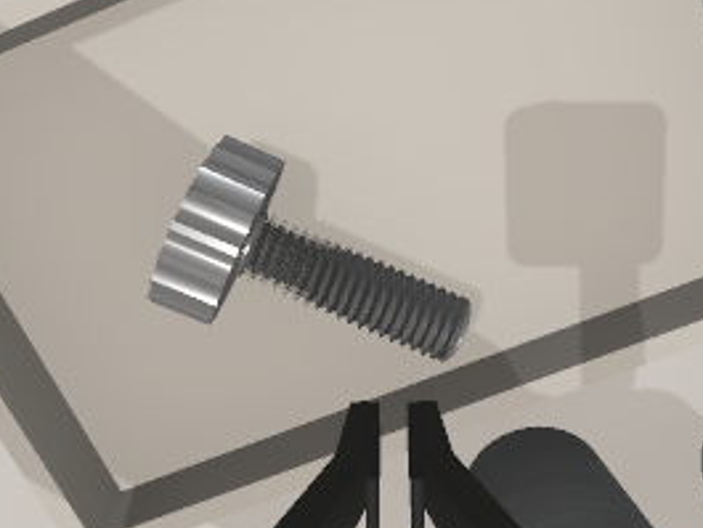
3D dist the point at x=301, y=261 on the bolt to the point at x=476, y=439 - 10 cm.
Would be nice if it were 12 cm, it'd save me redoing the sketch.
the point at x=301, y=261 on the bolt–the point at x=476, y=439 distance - 10 cm.
